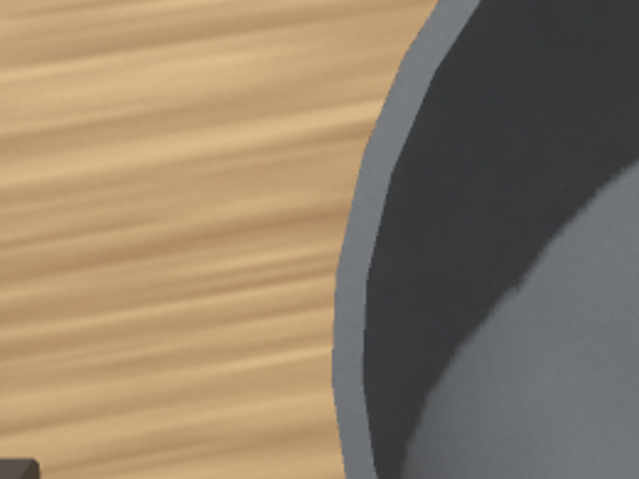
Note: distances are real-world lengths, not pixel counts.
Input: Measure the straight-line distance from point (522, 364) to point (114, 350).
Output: 56 mm
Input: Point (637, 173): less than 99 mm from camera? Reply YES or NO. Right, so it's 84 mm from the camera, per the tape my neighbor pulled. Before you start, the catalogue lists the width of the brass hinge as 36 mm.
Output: YES
